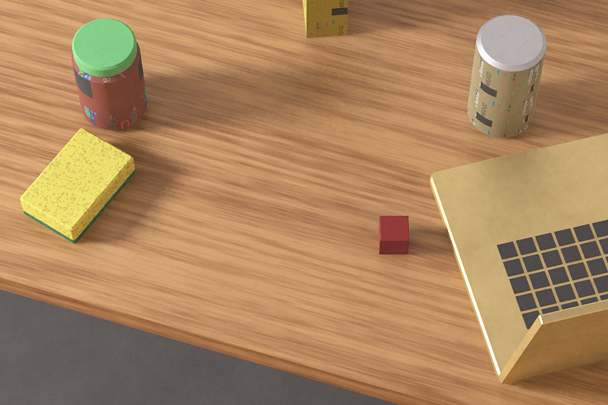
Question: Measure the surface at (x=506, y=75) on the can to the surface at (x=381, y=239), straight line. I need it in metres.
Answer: 0.19 m.

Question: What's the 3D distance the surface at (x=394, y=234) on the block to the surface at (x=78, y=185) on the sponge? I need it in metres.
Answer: 0.31 m.

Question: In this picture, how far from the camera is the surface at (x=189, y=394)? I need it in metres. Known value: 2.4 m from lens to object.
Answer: 2.4 m.

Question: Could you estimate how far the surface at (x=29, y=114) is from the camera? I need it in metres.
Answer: 1.79 m.

